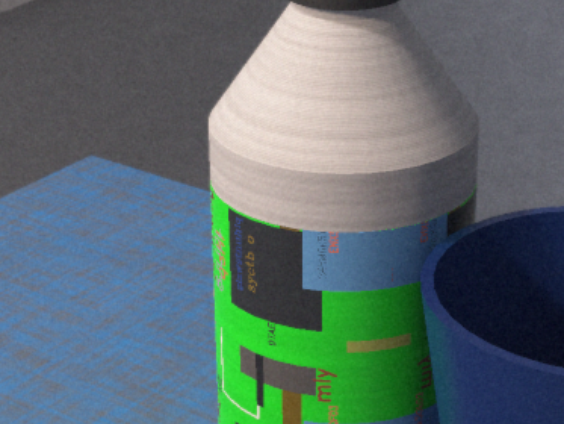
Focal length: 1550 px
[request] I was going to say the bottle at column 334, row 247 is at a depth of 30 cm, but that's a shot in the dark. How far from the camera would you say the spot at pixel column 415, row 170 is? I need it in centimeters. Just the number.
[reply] 36.3
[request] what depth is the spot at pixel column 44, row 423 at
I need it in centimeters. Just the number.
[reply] 45.8
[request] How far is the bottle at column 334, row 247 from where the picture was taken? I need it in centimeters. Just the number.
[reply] 36.7
